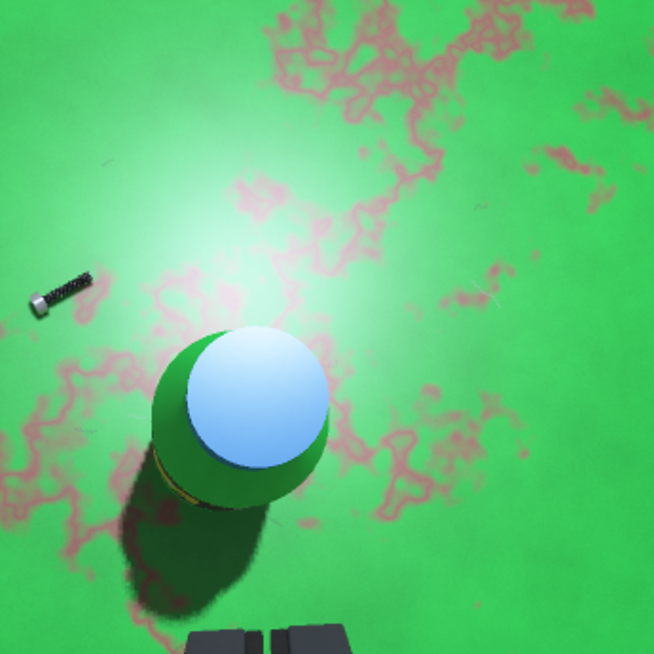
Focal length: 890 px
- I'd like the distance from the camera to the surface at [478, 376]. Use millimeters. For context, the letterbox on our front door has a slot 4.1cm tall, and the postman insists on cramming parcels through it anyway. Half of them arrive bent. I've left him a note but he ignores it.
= 333
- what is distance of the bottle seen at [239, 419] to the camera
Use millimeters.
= 184
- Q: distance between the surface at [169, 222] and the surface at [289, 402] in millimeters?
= 155
